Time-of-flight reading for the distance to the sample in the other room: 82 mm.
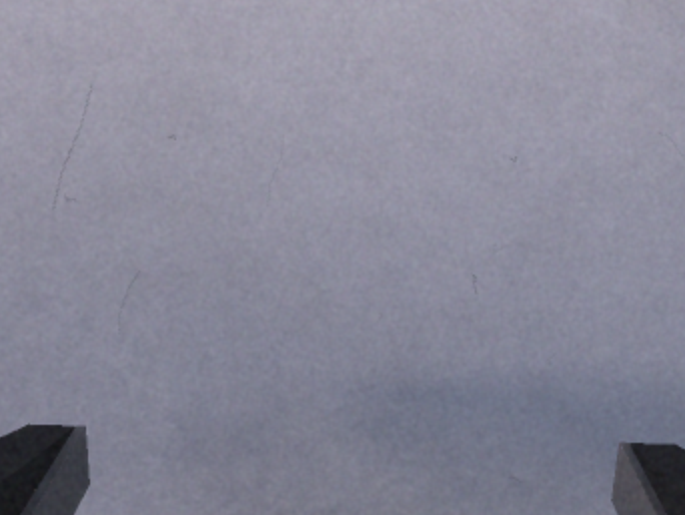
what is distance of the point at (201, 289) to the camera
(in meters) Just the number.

0.161

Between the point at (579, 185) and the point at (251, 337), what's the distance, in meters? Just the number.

0.071

